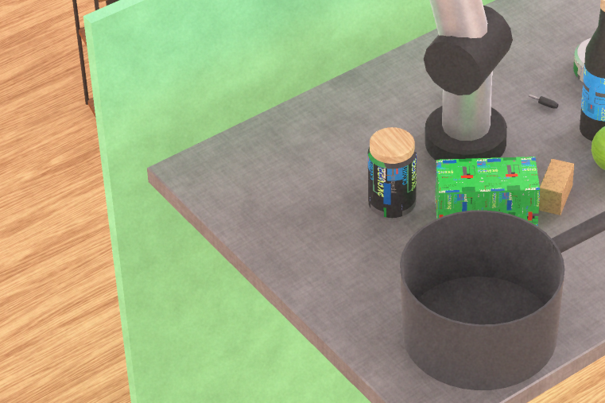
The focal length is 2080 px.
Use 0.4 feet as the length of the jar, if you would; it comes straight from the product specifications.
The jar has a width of 0.2 feet.
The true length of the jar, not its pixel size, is 0.4 feet.
